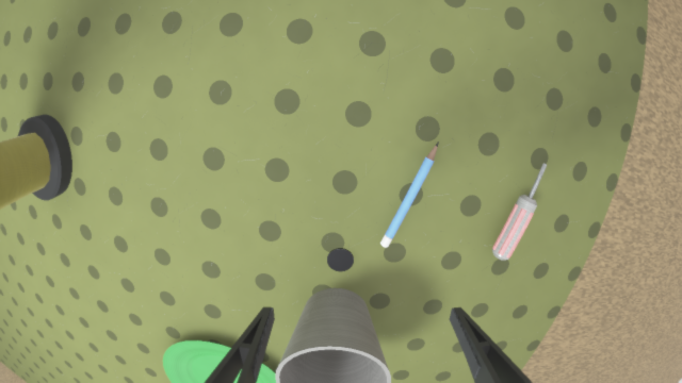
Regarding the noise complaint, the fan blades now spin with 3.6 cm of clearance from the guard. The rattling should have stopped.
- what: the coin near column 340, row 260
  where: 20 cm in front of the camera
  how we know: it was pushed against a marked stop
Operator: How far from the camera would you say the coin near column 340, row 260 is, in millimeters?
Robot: 200 mm
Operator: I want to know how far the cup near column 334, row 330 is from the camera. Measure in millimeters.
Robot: about 159 mm
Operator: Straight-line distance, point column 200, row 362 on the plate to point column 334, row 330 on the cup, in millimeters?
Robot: about 166 mm
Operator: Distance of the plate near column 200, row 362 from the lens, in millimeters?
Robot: about 238 mm
